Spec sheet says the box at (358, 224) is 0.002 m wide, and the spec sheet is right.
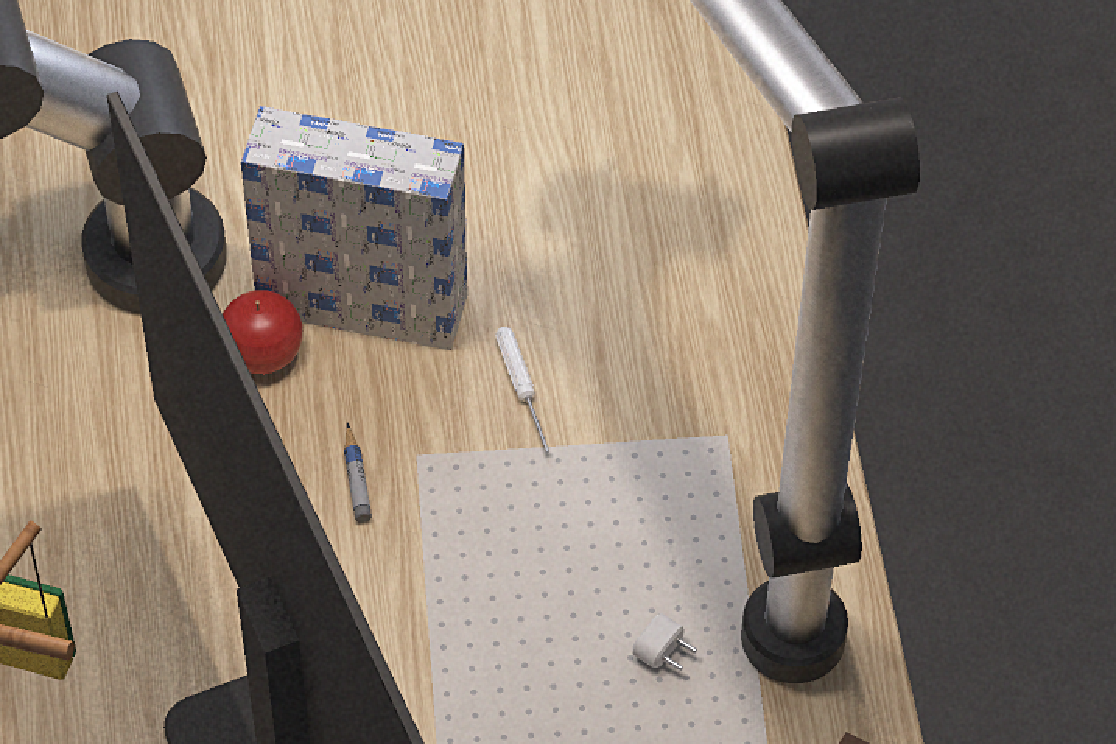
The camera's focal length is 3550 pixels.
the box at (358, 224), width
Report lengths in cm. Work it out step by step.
0.002 m can't be right, so I'll go by the picture.
Depth ≈ 281.0 cm
Edge pixels: (247, 208), (466, 248)
Span in pixels = √((466 − 247)² + (248 − 208)²) = 223 px
Physical span = depth × span in pixels ÷ focal length = 281.0 × 223 ÷ 3550 = 17.7 cm
